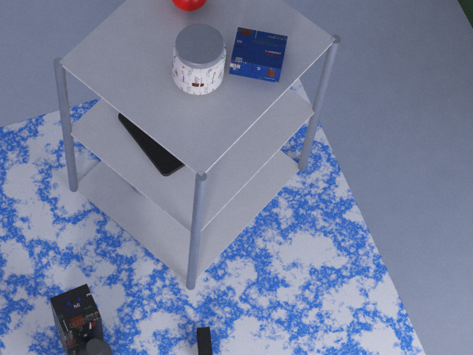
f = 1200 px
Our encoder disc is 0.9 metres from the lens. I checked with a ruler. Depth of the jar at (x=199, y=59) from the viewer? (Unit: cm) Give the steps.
True size ~ 8.5 cm
Edges: (172, 57), (225, 61)
Size in pixels = sqrt((225 - 172)**2 + (61 - 57)**2) = 53 px
Depth = focal length * true size / size in pixels = 1200 * 8.5 / 53 = 192.5 cm
